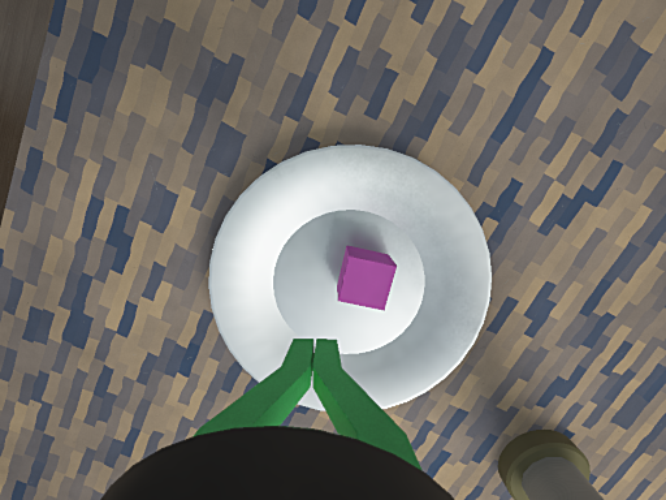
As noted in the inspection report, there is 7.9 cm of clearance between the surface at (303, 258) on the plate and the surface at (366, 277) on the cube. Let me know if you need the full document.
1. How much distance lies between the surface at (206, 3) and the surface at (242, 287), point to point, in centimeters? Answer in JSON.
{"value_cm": 27.3}
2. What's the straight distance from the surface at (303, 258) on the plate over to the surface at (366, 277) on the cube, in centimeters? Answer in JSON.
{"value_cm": 7.9}
